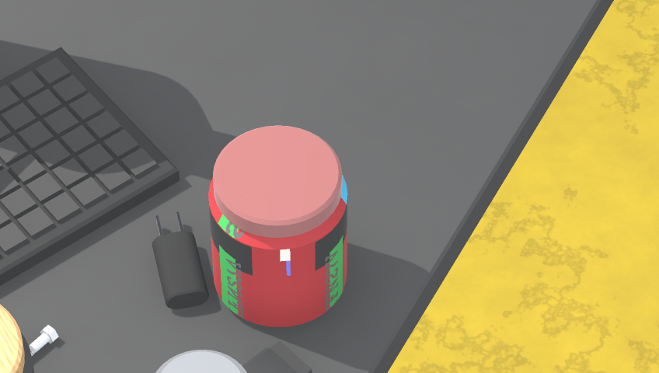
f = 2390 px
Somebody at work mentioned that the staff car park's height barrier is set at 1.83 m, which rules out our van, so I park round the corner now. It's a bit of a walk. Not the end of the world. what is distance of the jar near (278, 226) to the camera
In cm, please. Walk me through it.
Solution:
True span ≈ 12.0 cm
Endpoints: (277, 125), (277, 326)
Span in the image = 326 - 125 = 201 px
Distance from the camera = focal length × true span / span in the image = 2390 × 12.0 / 201 = 142.7 cm
